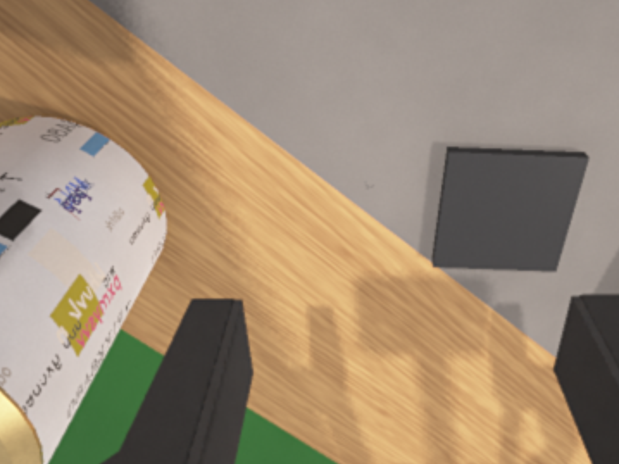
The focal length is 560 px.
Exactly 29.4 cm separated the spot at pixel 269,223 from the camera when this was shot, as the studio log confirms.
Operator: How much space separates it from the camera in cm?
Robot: 29.4 cm
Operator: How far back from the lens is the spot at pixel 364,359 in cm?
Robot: ~34.2 cm
